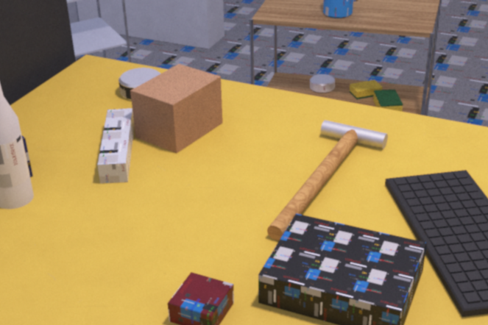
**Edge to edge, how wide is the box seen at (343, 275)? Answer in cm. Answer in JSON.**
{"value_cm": 18.2}

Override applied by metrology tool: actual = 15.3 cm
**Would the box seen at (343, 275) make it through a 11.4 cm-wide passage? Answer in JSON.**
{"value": false}

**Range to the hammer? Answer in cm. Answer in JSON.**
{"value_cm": 100.5}

